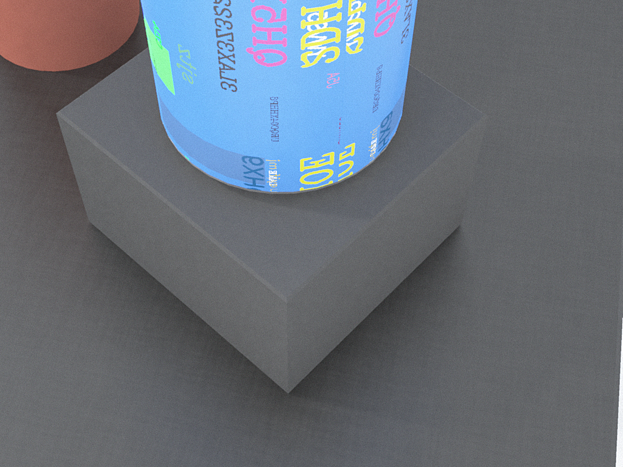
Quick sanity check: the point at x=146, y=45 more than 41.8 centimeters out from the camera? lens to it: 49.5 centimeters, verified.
yep
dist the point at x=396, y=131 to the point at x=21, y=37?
19.5 centimeters
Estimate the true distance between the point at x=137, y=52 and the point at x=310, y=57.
21.9 centimeters
